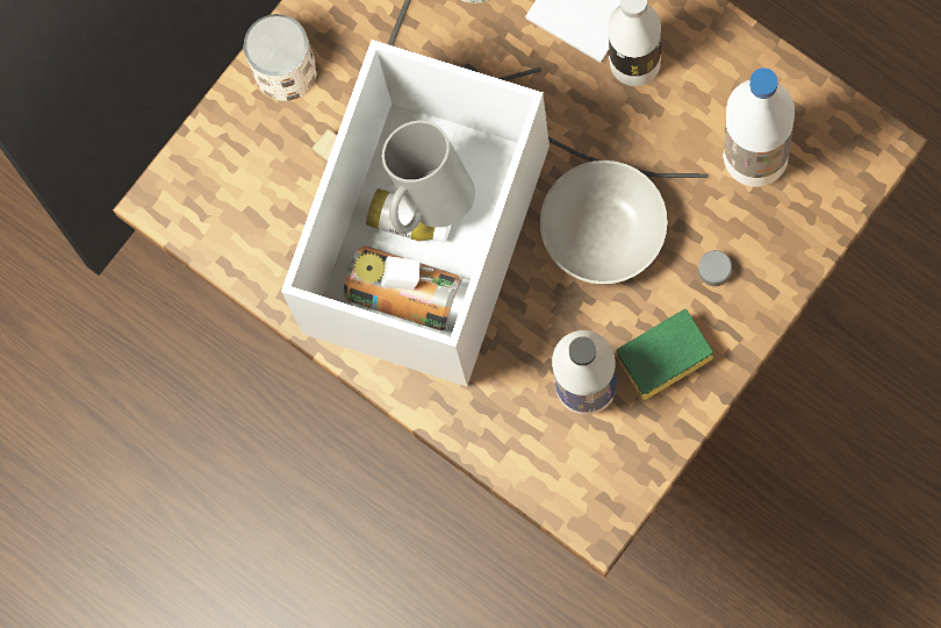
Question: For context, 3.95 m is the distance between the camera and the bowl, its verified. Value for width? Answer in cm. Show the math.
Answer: Distance = 395.0 cm (from the question)
Endpoints: (540, 222), (666, 222)
Apparent span = 666 - 540 = 126 px
Focal length: about 3250 px
Physical span = distance * apparent span / focal length = 395.0 * 126 / 3250 = 15.3 cm
